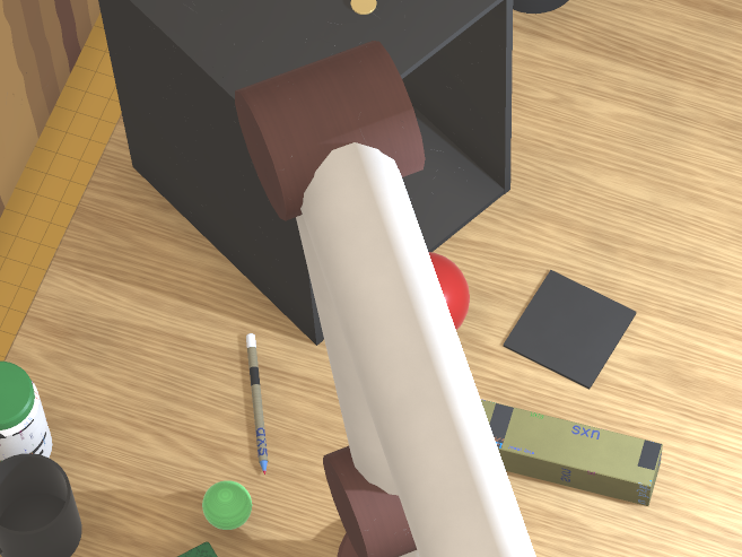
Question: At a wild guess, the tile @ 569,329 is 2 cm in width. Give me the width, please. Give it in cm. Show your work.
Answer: Depth ≈ 268.7 cm
Edges: (526, 307), (612, 350)
Size in pixels = √((612 − 526)² + (350 − 307)²) = 96 px
Focal length ≈ 2960 px
True size = depth × size in pixels / focal length = 268.7 × 96 / 2960 = 8.7 cm
